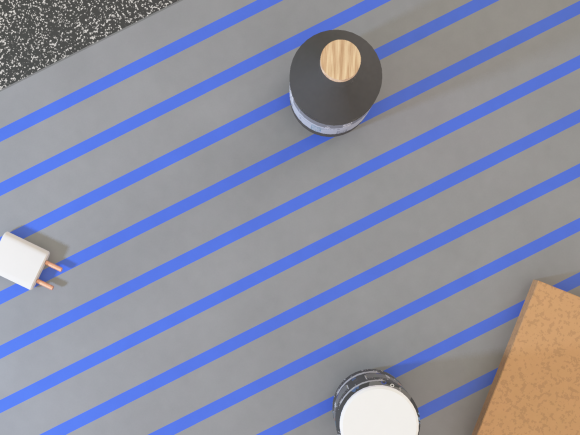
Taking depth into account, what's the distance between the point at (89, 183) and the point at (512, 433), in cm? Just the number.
45.7

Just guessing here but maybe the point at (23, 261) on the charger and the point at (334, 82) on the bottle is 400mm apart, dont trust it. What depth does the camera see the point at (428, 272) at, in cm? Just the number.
143.1

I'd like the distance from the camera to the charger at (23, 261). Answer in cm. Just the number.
141.7

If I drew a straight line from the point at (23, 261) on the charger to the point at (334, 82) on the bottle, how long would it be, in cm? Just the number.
40.7

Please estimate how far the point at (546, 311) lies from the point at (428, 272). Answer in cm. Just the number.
11.5

